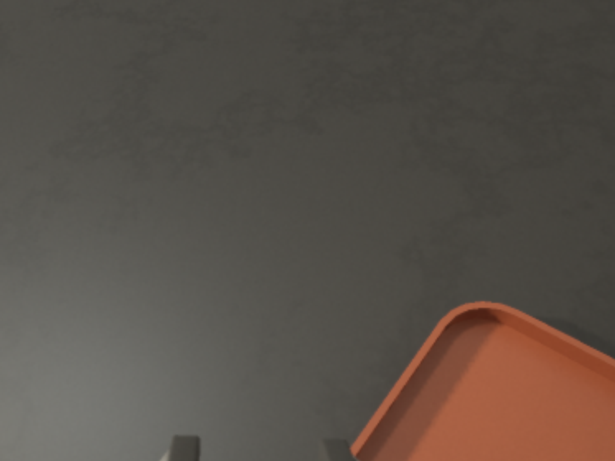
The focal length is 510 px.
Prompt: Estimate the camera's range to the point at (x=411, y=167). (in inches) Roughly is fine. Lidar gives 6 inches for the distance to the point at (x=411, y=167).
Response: 6 inches

